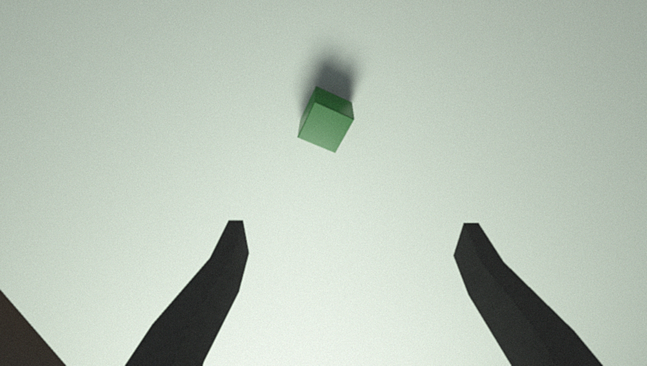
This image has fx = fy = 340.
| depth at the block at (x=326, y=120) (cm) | 23.7 |
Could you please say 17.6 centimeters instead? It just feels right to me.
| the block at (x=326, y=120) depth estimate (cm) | 23.7 |
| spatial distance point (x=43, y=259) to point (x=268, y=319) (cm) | 25.4 |
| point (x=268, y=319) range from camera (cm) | 42.9 |
